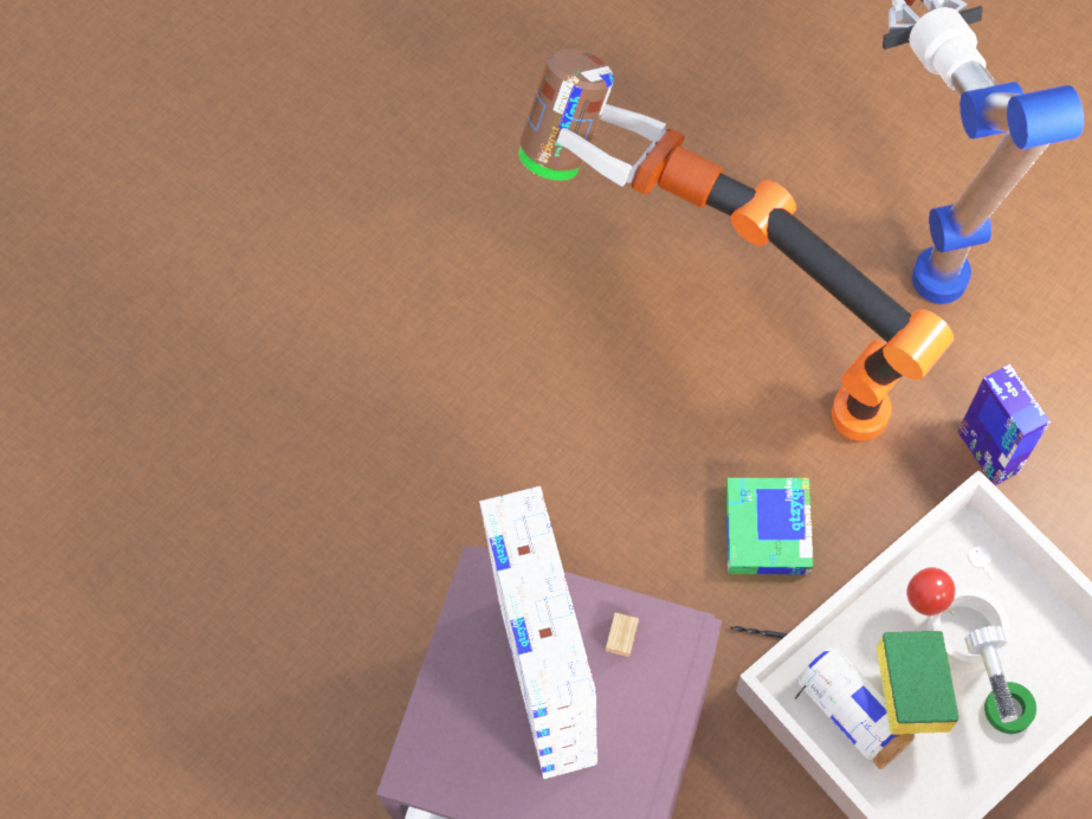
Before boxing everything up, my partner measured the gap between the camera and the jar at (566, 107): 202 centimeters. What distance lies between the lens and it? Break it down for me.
Distance from the camera ~ 202.0 cm (given)
So the depth is 202.0 cm.
